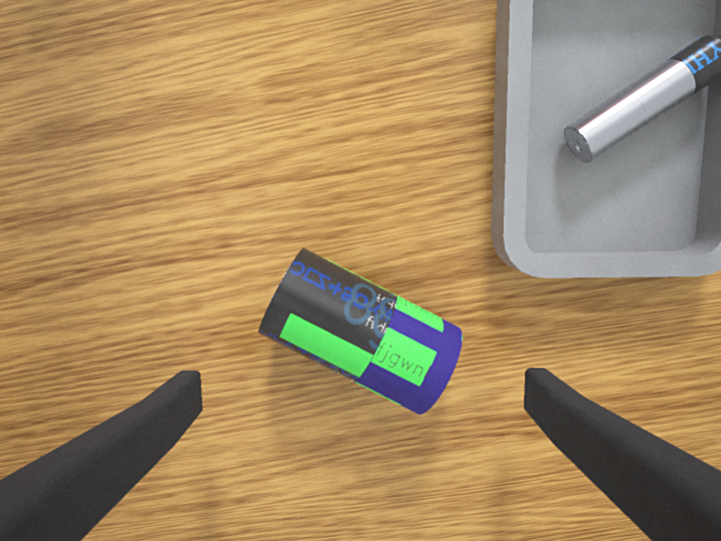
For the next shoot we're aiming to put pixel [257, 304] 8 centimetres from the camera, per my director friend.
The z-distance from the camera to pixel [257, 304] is 17 centimetres.
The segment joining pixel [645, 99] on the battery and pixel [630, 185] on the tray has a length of 3 centimetres.
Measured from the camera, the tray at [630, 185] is 16 centimetres away.
